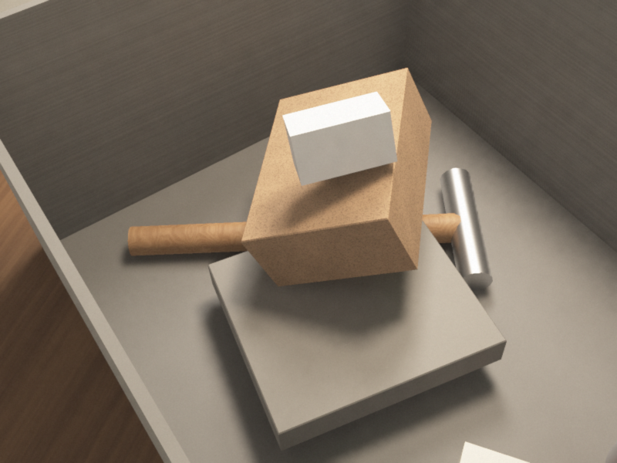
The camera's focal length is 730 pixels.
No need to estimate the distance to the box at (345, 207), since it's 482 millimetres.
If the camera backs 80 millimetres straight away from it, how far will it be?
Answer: That comes to 562 millimetres.
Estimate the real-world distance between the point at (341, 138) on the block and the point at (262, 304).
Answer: It comes to 146 millimetres.
